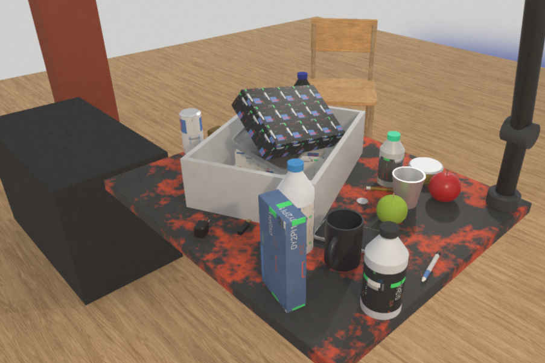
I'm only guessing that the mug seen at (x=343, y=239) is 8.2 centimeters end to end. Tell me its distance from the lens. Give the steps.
Real span ≈ 11.5 cm
Edge pixels: (342, 270), (345, 208)
Span in pixels = √((345 − 342)² + (270 − 208)²) = 62 px
Focal length ≈ 490 px
Depth = focal length × real span / span in pixels = 490 × 11.5 / 62 = 90.9 cm
